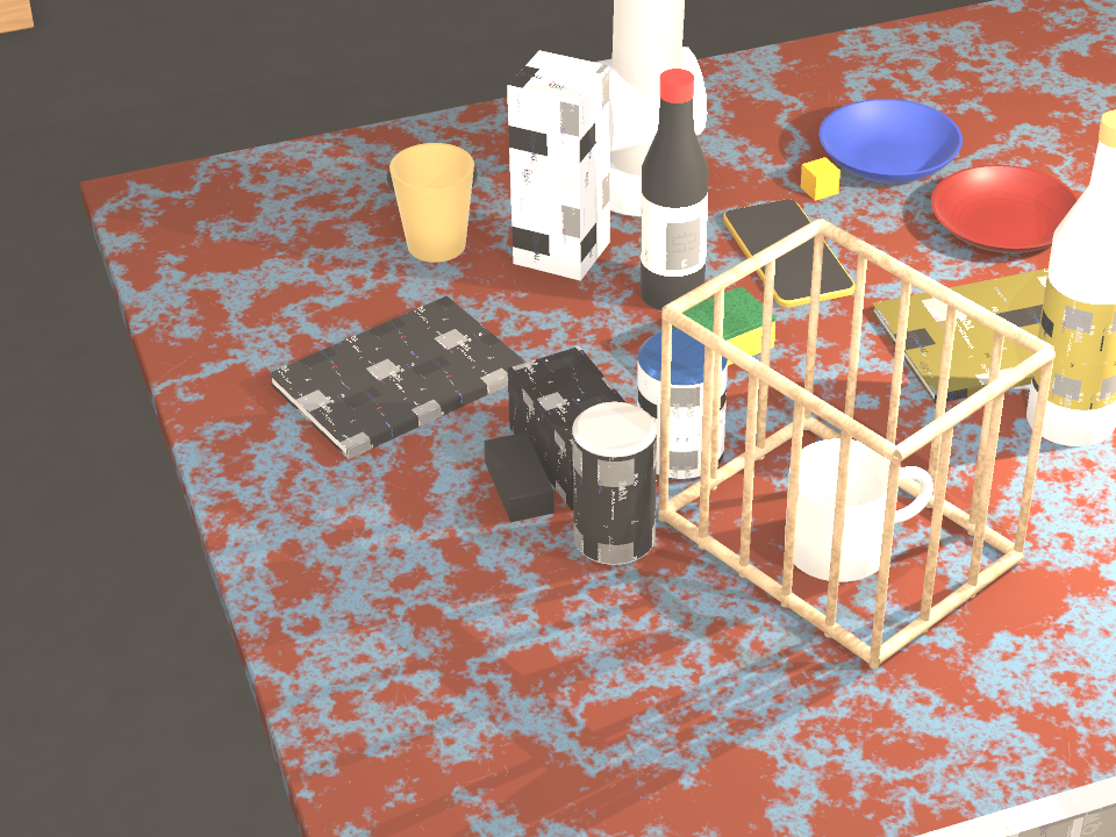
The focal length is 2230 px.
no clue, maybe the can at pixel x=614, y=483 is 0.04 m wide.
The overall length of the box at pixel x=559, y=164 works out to 0.21 m.
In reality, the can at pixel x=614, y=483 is 0.06 m wide.
